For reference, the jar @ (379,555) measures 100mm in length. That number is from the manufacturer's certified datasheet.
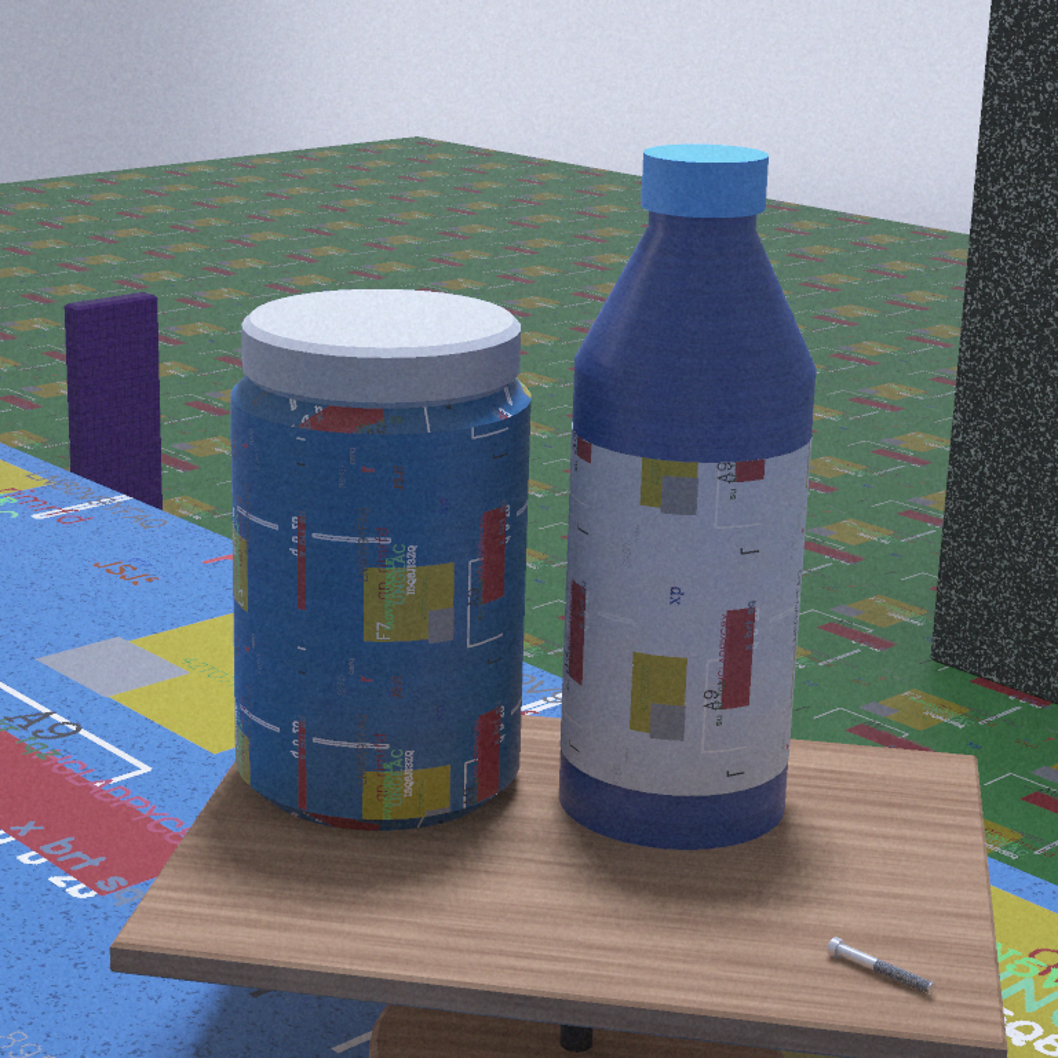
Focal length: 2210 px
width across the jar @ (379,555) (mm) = 53
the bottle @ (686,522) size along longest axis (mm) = 125
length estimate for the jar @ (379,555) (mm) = 100
